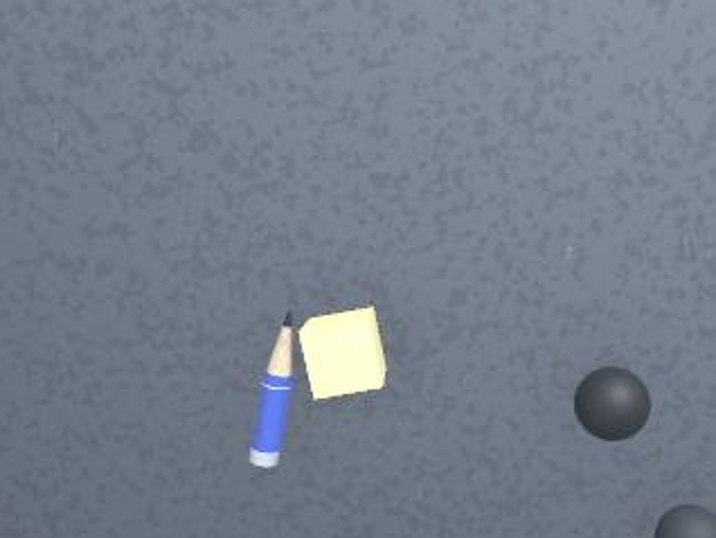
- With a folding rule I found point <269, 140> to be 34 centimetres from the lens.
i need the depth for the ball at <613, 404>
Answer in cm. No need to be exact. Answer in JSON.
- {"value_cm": 30}
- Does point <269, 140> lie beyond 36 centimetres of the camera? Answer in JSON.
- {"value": false}
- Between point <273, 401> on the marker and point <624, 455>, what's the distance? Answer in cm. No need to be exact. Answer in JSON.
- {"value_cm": 19}
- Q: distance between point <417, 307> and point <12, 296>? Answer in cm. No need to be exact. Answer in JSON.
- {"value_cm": 21}
